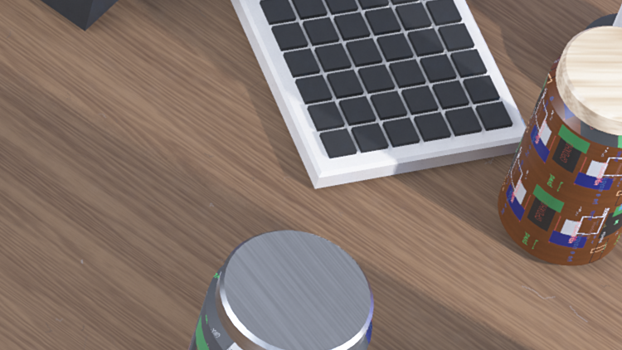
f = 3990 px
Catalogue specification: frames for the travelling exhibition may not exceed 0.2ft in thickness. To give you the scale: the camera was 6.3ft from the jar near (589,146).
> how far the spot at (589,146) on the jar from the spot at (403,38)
Around 0.5ft.
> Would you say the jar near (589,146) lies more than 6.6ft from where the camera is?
Nope.
